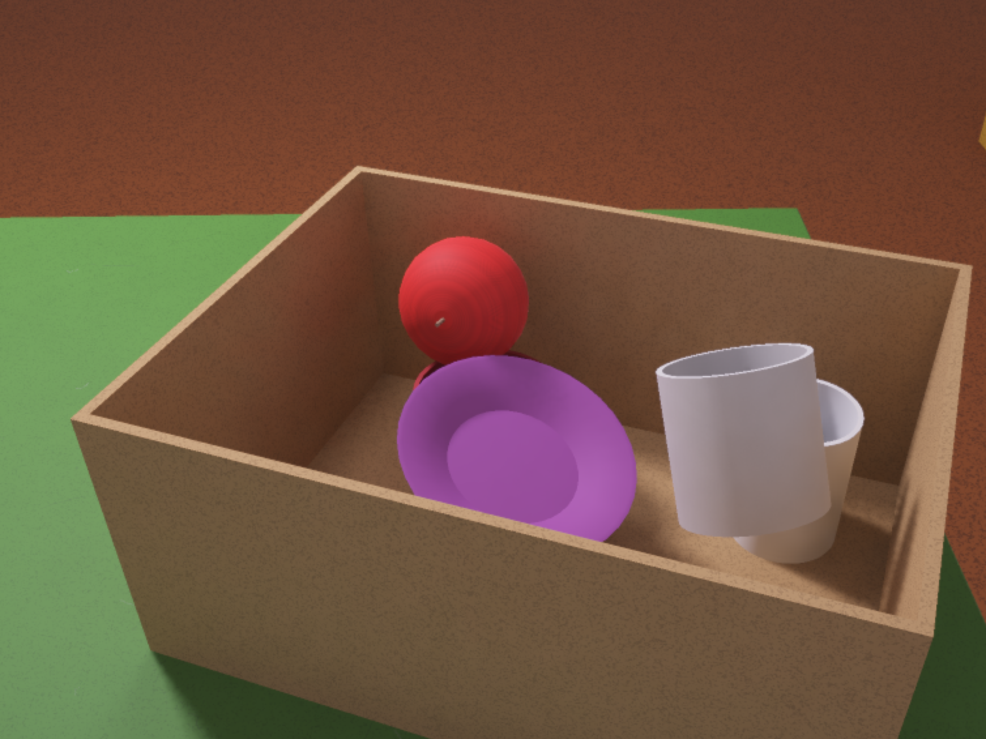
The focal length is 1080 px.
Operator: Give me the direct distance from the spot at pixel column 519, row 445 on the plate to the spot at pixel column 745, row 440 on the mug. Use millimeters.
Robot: Approximately 164 millimeters
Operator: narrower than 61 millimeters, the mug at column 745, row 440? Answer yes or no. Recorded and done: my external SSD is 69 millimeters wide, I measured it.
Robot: No
